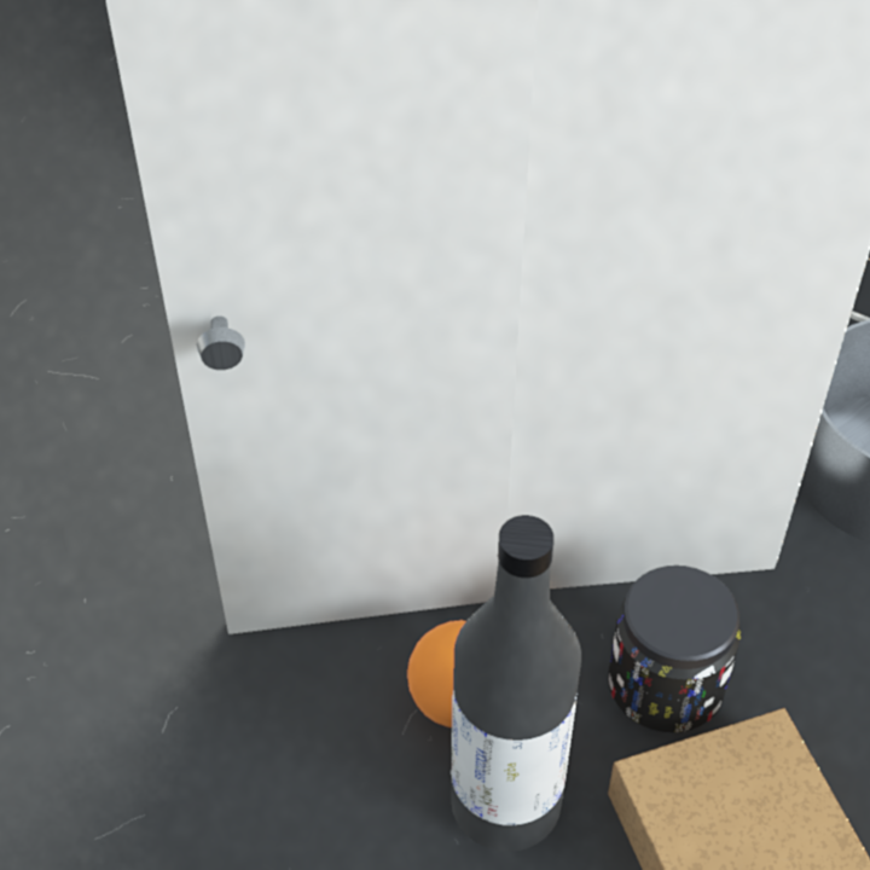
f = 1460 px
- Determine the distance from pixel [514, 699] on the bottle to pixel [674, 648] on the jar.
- 0.177 m
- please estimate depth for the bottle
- 0.843 m
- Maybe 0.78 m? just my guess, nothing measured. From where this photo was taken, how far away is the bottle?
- 0.843 m
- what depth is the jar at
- 0.979 m
